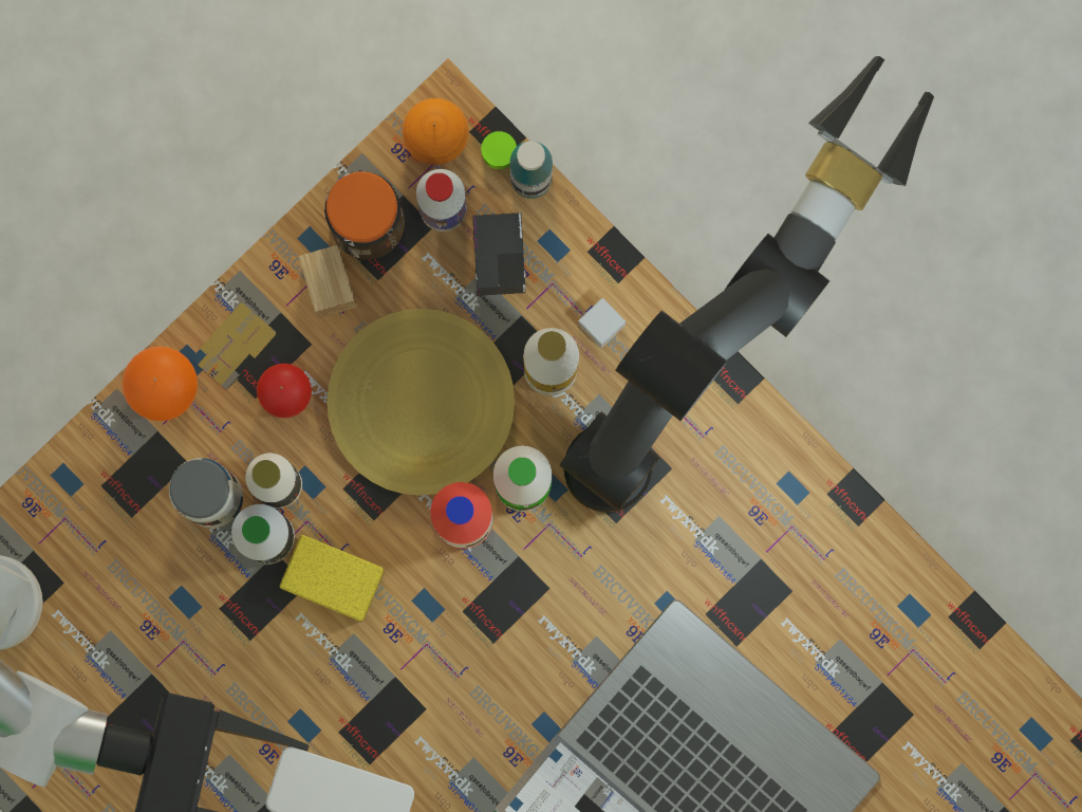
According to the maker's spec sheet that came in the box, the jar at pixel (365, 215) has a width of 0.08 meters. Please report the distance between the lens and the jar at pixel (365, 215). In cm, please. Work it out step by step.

Actual size = 8.0 cm (from the question)
Edge pixels: (330, 229), (398, 202)
Size in pixels = √((398 - 330)² + (229 - 202)²) = 73 px
Focal length ≈ 2980 px
Depth = focal length · actual size / size in pixels = 2980 · 8.0 / 73 = 326.6 cm
